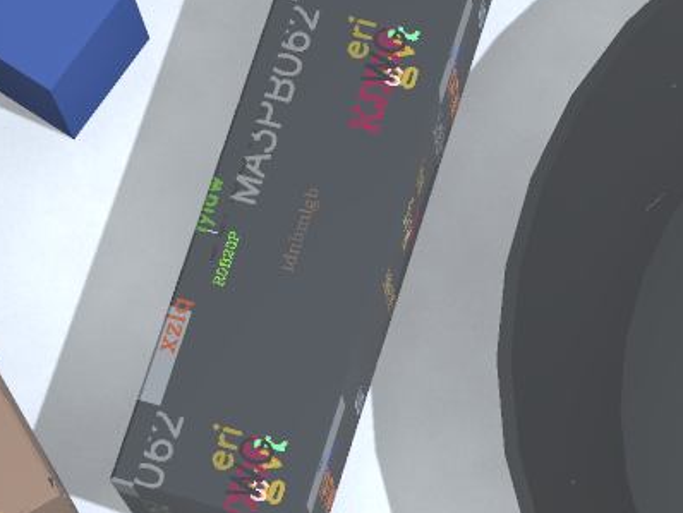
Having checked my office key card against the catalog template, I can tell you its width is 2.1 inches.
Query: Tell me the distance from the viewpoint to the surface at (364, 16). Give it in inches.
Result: Roughly 23.1 inches.
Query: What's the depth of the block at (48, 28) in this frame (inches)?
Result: Roughly 23.6 inches.
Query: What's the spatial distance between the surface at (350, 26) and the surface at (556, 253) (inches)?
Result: Roughly 2.8 inches.
